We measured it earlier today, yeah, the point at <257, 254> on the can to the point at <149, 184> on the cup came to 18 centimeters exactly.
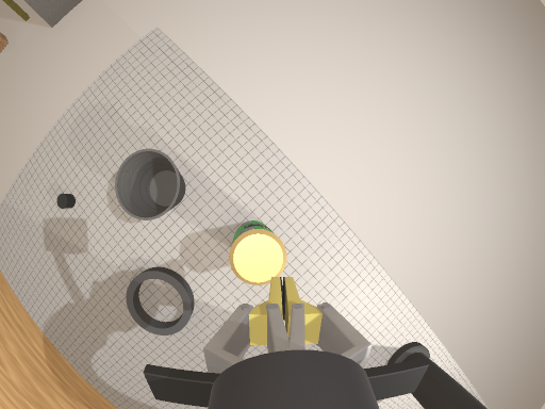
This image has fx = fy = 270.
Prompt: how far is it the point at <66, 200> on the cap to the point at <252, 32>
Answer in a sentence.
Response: I get 91 centimeters.

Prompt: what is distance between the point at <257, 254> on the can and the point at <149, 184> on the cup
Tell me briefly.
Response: Straight line: 18 centimeters.

